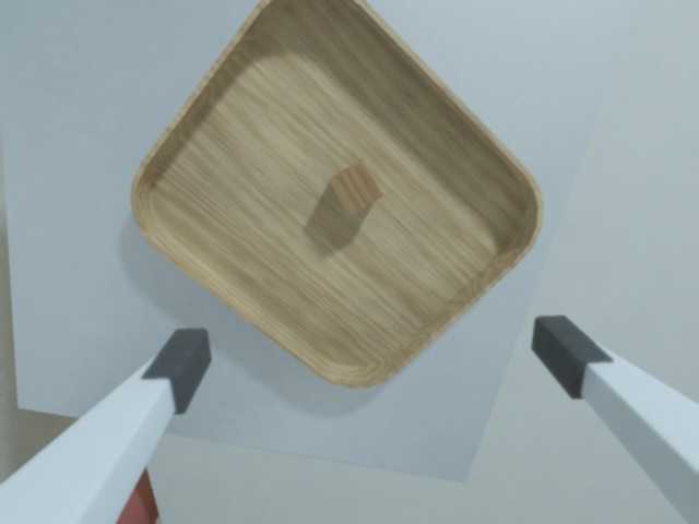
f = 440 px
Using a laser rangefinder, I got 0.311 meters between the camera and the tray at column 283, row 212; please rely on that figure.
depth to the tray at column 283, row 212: 0.311 meters.
